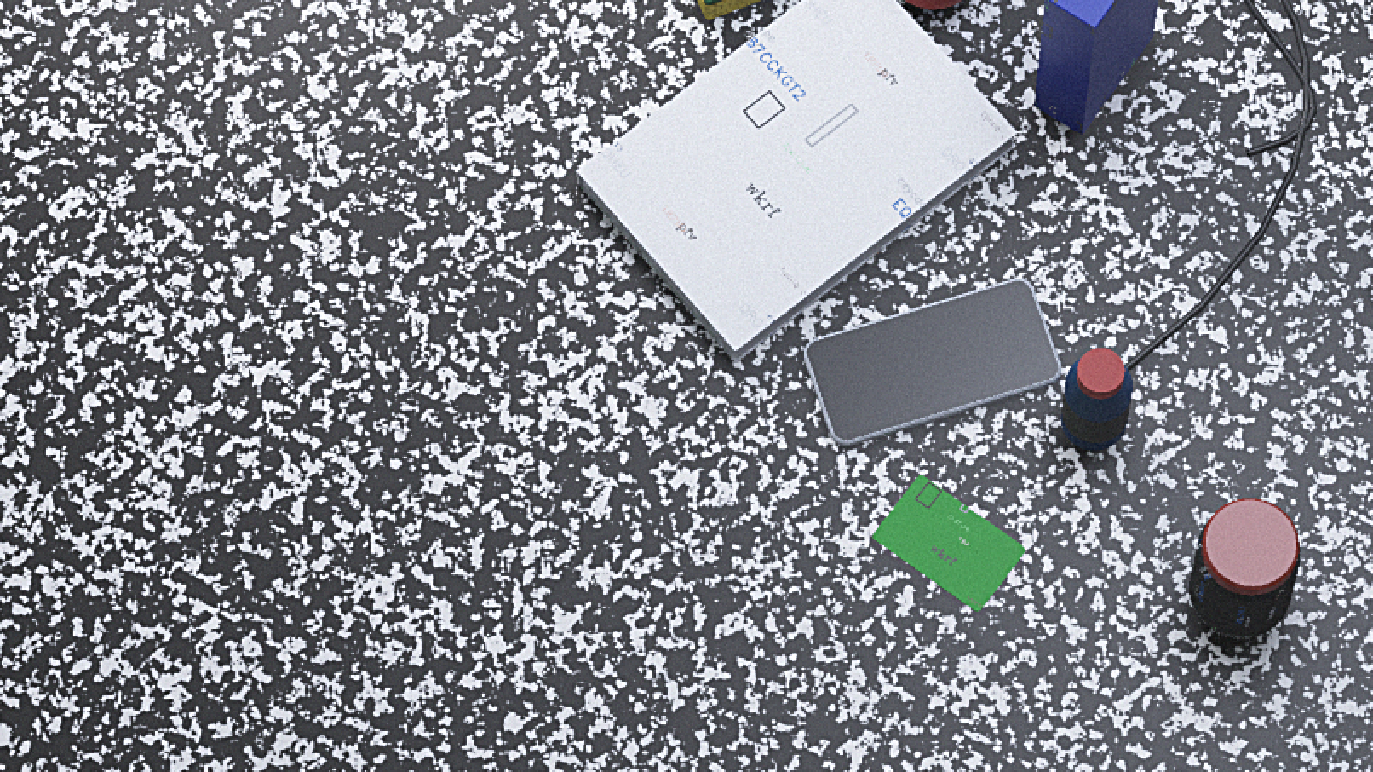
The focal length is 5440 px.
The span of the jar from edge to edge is 0.2 ft.
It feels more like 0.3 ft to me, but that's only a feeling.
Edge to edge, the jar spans 0.2 ft.
